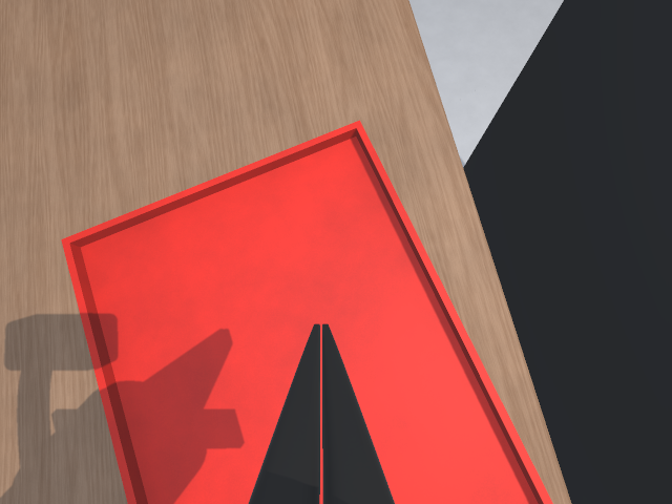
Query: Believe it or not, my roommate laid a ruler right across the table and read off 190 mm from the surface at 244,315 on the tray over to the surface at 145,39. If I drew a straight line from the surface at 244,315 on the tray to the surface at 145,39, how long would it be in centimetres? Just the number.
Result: 19
